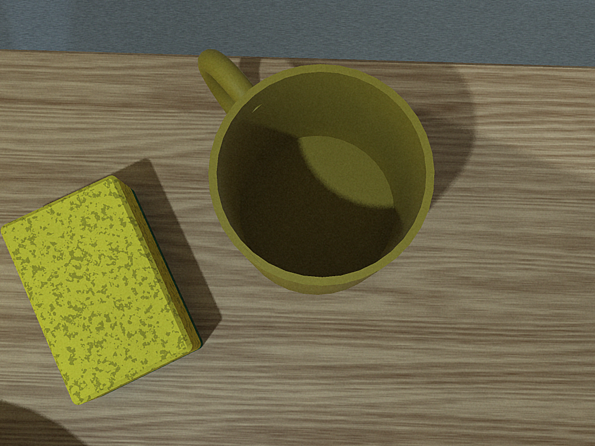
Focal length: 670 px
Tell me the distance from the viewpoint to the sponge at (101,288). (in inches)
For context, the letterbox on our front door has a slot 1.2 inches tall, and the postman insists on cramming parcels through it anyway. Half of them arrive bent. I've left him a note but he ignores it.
11.7 inches.
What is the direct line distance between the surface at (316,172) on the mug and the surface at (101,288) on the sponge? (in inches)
4.6 inches.
